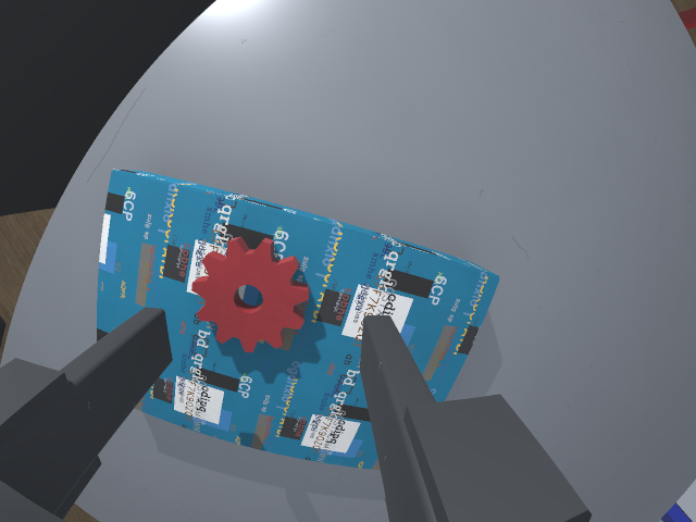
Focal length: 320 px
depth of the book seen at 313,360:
14.3 centimeters
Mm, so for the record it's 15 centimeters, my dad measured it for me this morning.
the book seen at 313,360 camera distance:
15 centimeters
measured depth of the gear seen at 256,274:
12.8 centimeters
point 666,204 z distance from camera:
19.4 centimeters
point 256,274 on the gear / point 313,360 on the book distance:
5.3 centimeters
